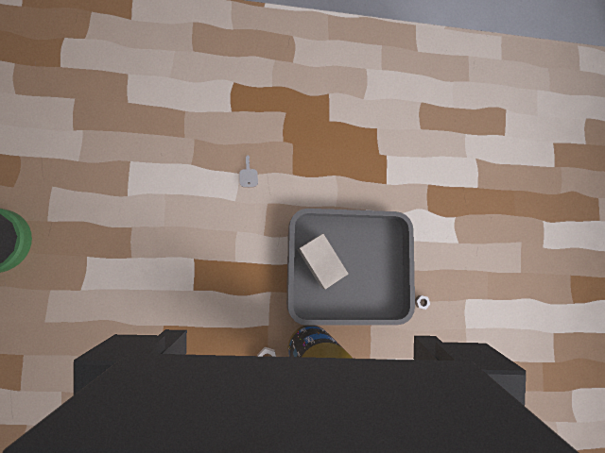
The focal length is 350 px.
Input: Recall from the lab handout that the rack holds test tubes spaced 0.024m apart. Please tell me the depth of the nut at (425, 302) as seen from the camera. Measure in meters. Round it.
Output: 0.55m
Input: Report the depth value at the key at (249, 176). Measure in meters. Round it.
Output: 0.54m
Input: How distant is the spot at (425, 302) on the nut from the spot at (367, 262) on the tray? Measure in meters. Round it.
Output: 0.11m
